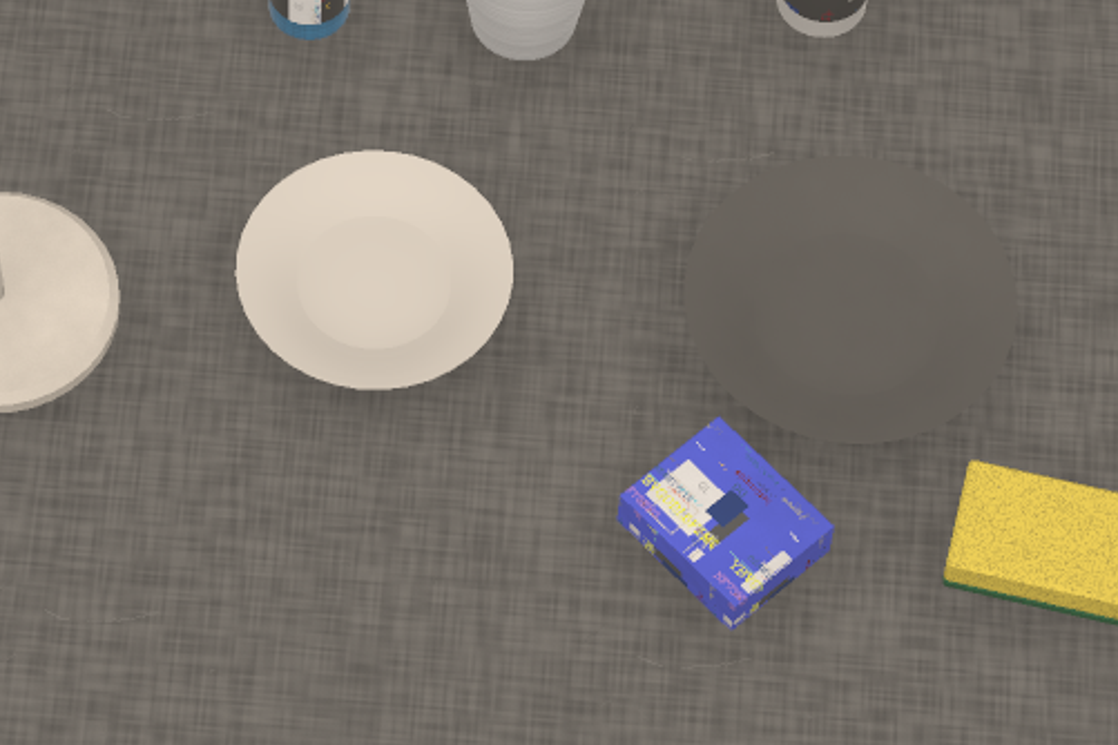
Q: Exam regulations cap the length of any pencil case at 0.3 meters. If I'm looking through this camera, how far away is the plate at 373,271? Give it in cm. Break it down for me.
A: True span: about 14.3 cm
Edges: (237, 271), (512, 271)
Apparent span = 512 - 237 = 275 px
Focal length: about 4930 px
Distance from the camera = focal length * true span / apparent span = 4930 * 14.3 / 275 = 256.4 cm
